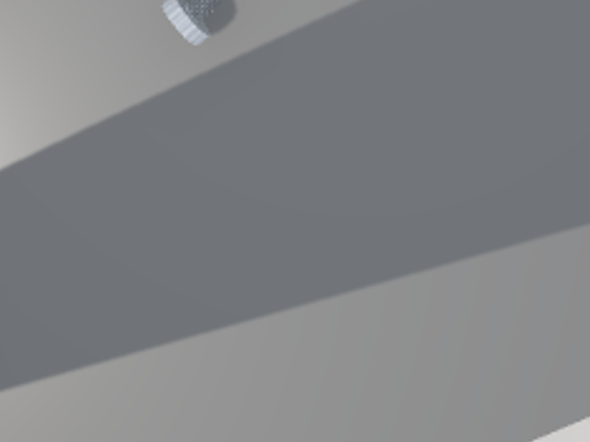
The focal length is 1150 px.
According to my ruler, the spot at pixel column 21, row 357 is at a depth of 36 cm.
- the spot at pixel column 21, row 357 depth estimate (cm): 36
